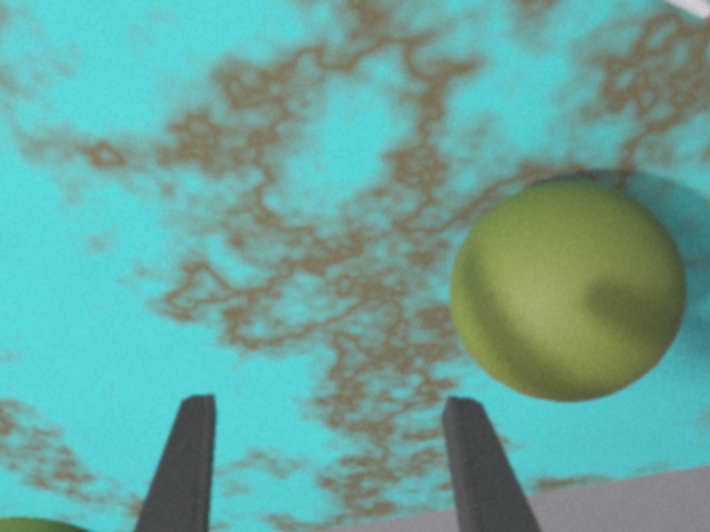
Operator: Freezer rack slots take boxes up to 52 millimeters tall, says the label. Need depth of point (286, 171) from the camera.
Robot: 229 millimeters
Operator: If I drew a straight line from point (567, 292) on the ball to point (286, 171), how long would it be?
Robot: 92 millimeters
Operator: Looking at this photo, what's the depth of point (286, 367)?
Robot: 308 millimeters
